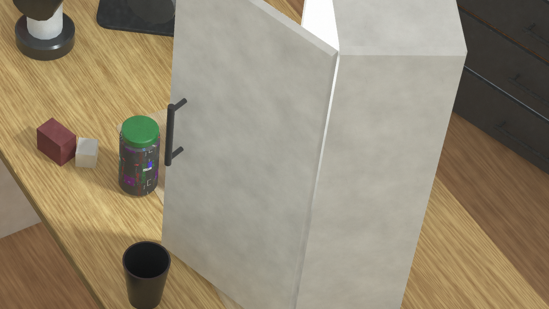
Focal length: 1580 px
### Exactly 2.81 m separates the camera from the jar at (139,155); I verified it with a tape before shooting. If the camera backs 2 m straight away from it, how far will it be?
4.81 m

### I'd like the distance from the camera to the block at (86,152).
2.91 m

